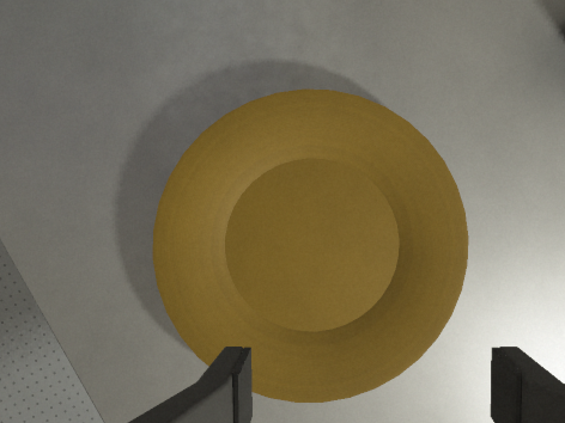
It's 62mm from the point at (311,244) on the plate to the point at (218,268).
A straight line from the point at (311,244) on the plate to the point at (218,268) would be 62mm long.
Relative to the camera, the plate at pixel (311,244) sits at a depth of 297mm.
